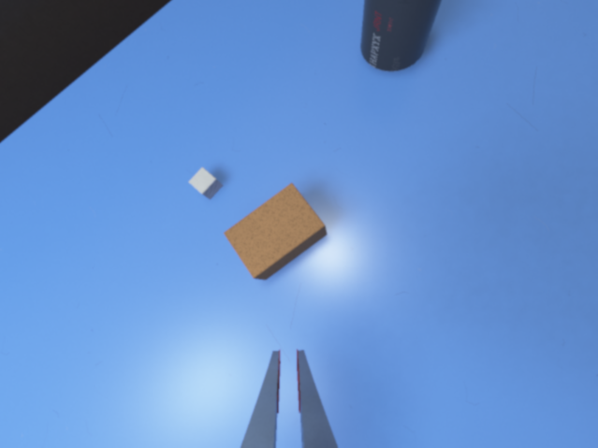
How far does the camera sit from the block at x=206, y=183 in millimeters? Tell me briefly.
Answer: The camera sees the block at x=206, y=183 at a depth of 325 millimeters.
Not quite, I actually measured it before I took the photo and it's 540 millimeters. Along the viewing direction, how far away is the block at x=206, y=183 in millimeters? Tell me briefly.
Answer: The z-distance from the camera to the block at x=206, y=183 is 540 millimeters.
